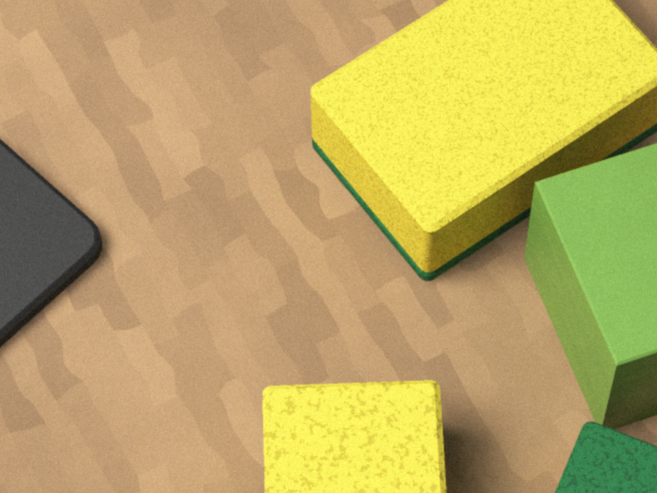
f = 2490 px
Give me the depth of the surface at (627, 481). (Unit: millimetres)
Approximately 785 mm.
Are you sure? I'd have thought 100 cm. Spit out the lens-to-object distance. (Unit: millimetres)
Approximately 785 mm.
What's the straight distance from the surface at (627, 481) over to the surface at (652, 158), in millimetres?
Approximately 104 mm.
